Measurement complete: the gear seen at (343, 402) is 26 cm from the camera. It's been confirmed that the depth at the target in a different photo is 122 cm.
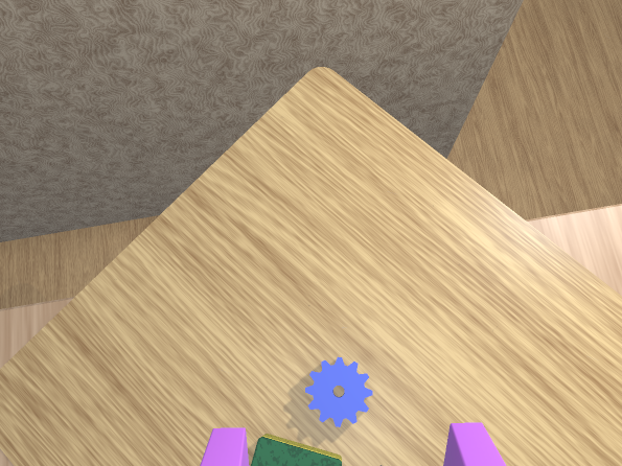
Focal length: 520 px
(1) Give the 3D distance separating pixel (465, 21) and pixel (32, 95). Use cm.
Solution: about 43.3 cm
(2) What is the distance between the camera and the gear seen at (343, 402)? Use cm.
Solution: 26 cm
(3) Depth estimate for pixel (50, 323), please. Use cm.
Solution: about 29.2 cm
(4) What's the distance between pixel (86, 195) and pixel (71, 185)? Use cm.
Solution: about 4.2 cm
